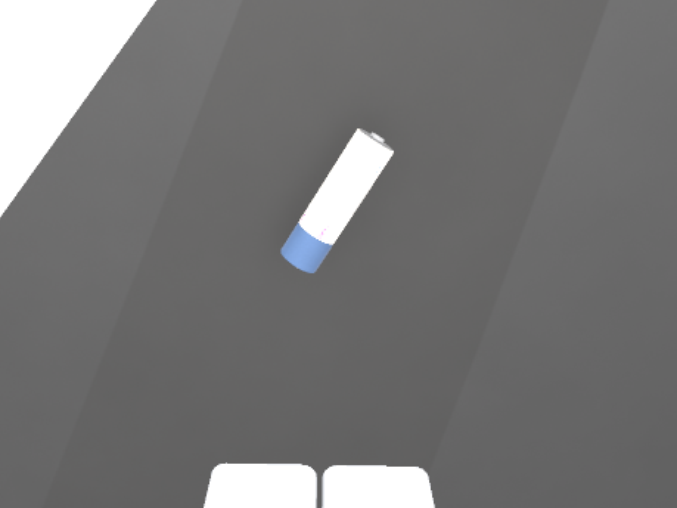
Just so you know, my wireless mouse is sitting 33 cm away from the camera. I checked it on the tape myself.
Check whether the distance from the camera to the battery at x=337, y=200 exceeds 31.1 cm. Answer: No
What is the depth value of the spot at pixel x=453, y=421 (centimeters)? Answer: 28.3
